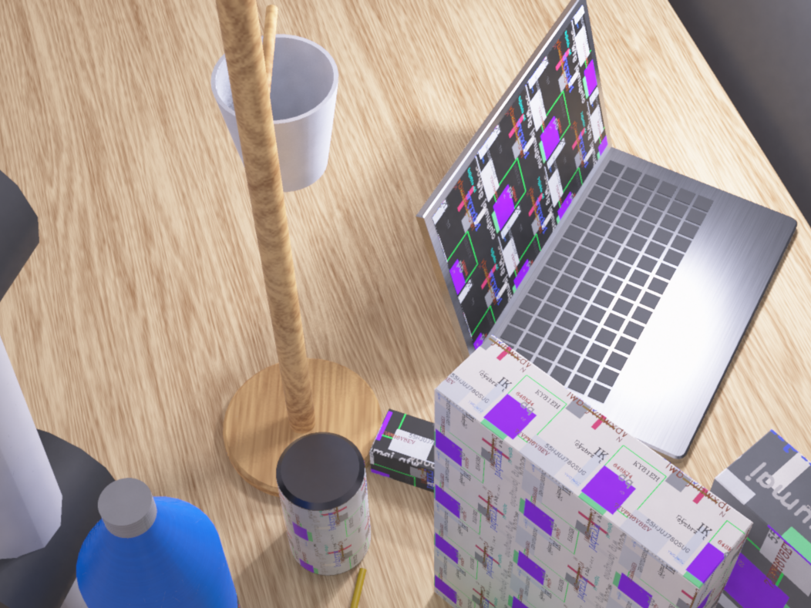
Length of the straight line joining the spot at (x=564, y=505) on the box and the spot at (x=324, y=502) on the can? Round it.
Somewhere around 24 cm.
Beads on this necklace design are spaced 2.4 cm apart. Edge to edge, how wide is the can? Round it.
6 cm
